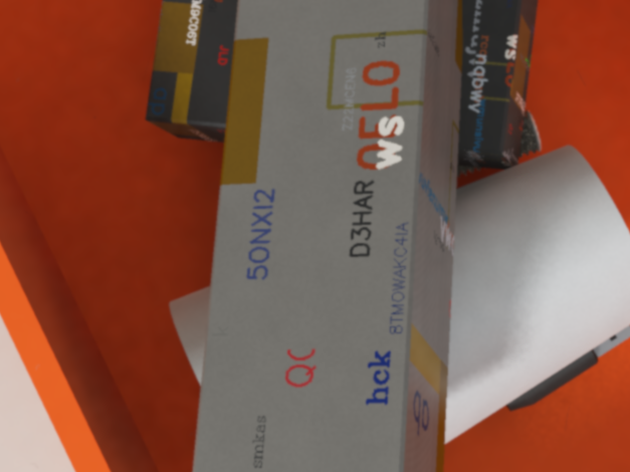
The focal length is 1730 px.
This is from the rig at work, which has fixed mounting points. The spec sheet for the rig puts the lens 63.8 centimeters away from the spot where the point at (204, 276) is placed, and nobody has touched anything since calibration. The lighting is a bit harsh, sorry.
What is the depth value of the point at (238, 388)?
About 50.1 centimeters
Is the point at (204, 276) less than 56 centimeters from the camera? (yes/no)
No
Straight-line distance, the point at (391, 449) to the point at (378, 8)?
About 13.9 centimeters
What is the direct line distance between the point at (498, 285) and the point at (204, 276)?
About 13.3 centimeters
